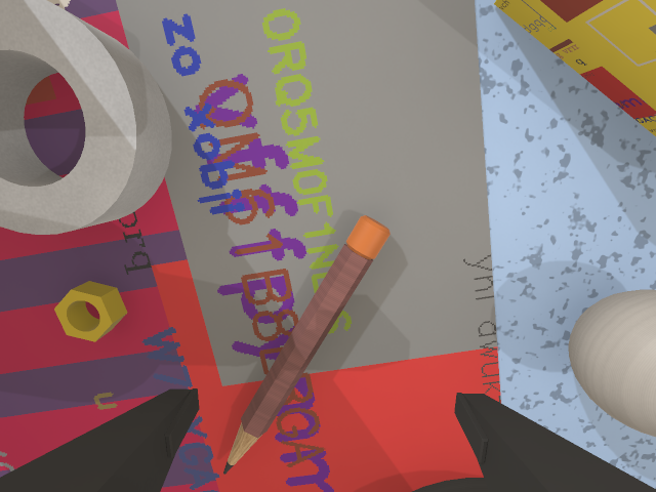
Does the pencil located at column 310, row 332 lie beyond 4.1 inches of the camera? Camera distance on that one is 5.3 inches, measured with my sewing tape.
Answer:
yes
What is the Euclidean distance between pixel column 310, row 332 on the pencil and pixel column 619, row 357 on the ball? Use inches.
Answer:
4.1 inches
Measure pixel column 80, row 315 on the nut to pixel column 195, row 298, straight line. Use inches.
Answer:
1.9 inches
